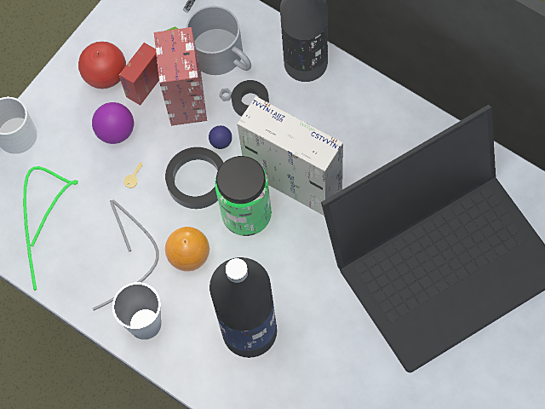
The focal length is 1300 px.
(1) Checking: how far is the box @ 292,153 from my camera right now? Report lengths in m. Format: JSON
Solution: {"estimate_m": 1.98}
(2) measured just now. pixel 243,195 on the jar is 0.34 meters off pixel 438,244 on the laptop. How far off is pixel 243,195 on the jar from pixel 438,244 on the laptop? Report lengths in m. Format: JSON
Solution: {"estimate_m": 0.34}
